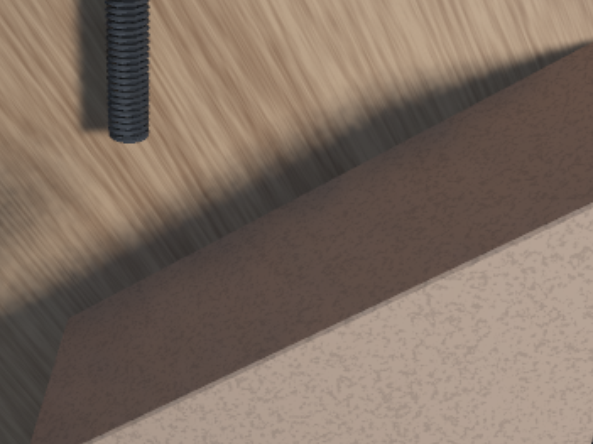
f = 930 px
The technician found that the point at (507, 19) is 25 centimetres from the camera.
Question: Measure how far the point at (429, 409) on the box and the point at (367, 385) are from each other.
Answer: Around 1.7 centimetres

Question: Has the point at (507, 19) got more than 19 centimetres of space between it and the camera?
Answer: Yes

